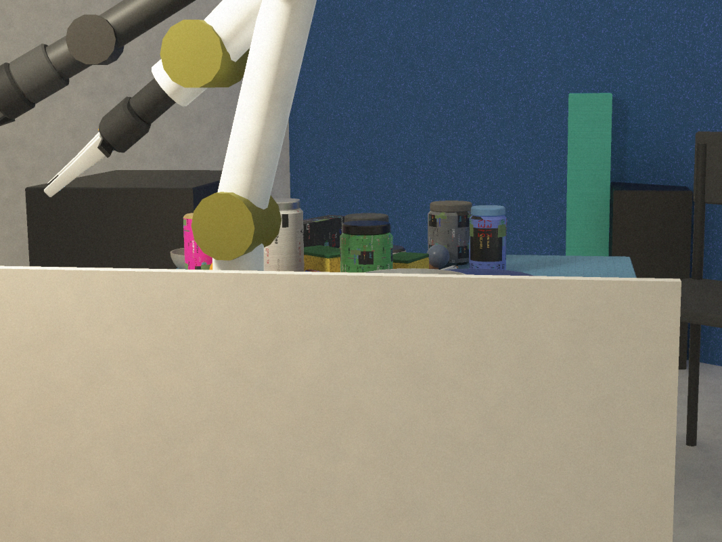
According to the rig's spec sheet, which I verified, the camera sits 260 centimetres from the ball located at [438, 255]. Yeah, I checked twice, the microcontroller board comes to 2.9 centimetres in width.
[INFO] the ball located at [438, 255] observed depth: 260 centimetres
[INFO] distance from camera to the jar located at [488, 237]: 252 centimetres
